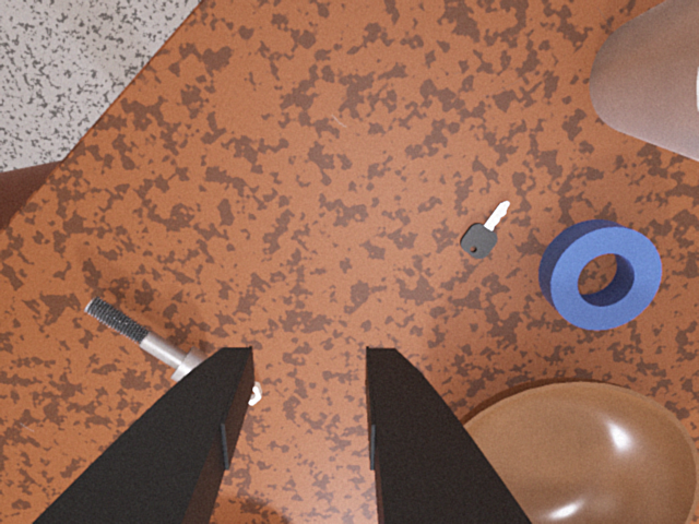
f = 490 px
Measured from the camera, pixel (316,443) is 328 millimeters away.
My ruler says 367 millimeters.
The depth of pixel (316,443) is 367 millimeters.
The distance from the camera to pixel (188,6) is 1197 millimeters.
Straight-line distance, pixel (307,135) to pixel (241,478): 264 millimeters.
